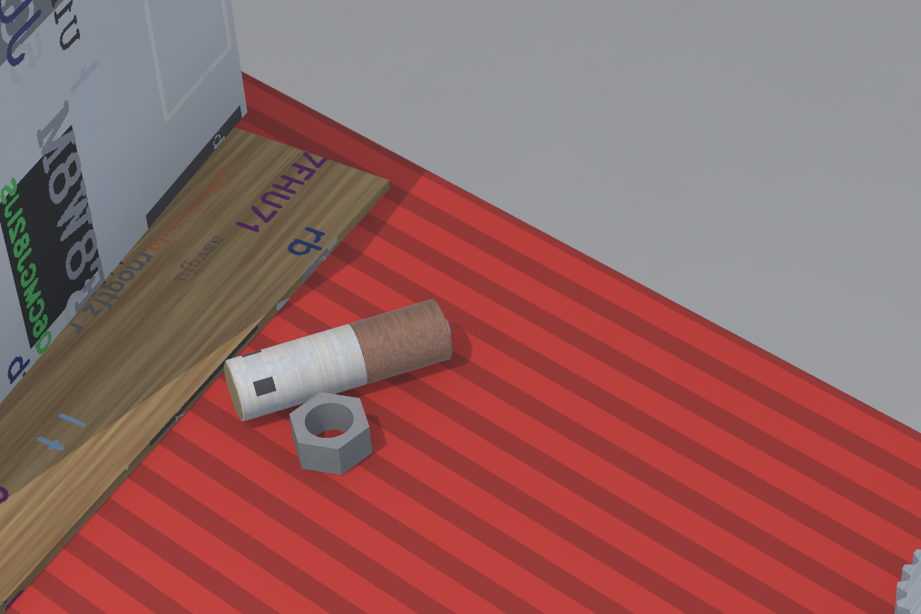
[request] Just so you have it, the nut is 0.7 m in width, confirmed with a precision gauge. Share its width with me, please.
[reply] 0.7 m can't be right. It looks like about 0.7 in.
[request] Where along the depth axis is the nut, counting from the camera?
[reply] Approximately 23.2 in.
